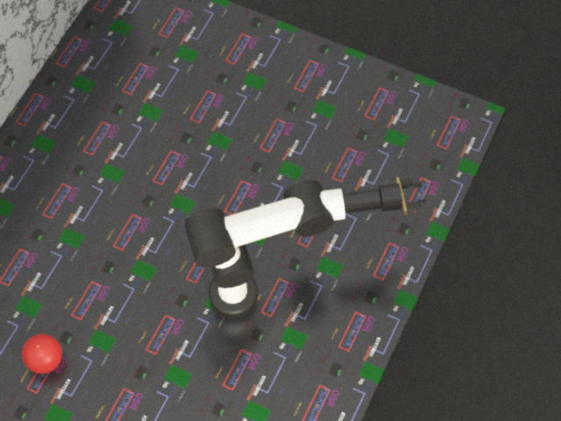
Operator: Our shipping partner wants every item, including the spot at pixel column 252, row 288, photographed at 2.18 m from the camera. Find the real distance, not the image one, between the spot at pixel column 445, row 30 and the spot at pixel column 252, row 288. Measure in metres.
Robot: 1.42 m
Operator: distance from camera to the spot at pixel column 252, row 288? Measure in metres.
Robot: 2.53 m
